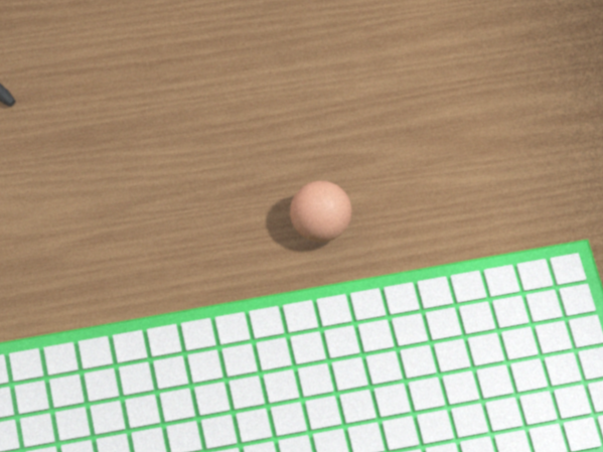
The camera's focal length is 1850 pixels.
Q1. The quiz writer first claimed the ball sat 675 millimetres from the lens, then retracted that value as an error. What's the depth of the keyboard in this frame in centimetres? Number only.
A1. 98.7

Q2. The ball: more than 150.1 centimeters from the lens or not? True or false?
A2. False

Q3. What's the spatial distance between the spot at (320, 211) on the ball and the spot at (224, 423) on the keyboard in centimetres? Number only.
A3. 13.1

